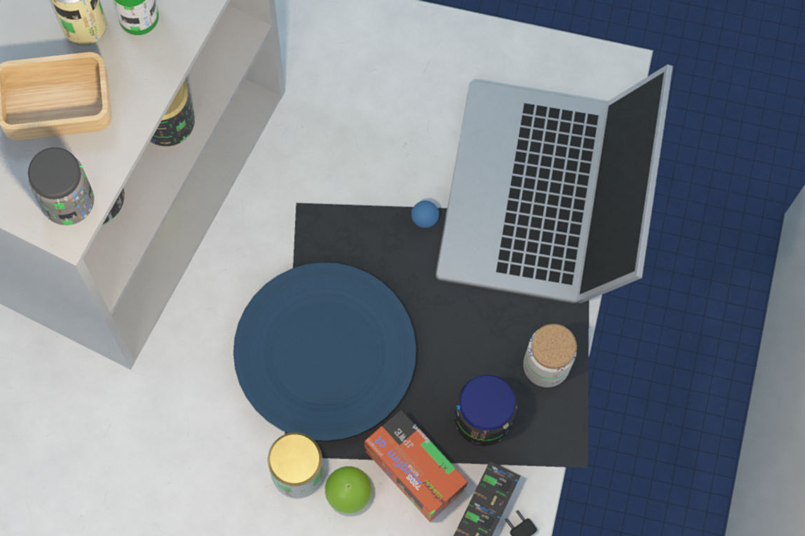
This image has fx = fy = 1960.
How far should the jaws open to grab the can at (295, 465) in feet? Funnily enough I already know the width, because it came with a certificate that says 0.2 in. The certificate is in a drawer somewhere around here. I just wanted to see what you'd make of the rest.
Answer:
0.2 in can't be right. It looks like about 0.2 ft.
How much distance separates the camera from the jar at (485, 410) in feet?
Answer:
8.8 ft
